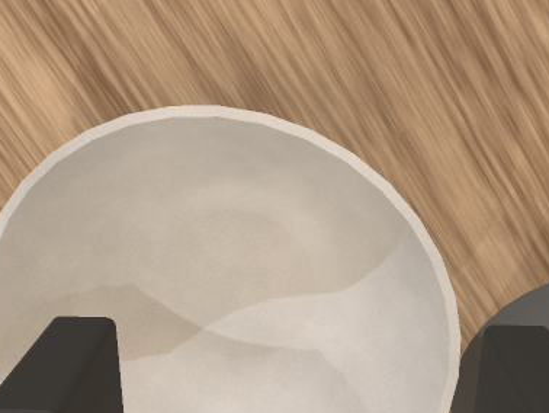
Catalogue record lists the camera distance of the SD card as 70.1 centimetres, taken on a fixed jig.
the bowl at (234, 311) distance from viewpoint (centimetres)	21.5
